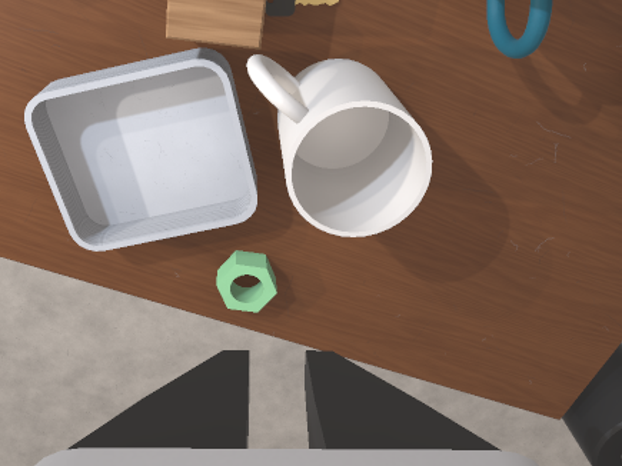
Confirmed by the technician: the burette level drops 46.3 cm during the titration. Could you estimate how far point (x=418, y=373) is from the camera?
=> Depth: 51.7 cm.
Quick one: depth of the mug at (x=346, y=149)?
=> Looks like 41.3 cm.
